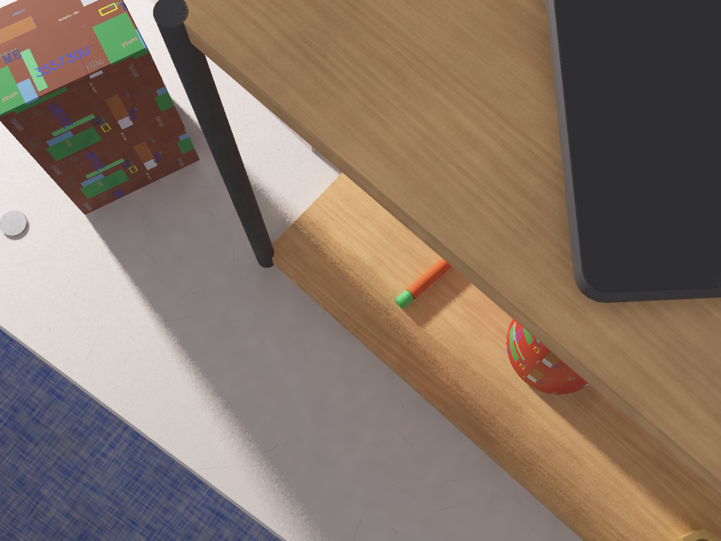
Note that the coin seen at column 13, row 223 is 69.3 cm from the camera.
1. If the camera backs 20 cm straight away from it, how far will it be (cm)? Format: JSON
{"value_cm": 89.3}
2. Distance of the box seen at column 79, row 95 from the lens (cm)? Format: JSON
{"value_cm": 55.5}
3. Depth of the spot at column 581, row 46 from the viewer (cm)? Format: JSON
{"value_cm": 35}
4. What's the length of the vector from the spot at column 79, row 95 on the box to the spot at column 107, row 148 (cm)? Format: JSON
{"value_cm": 7.3}
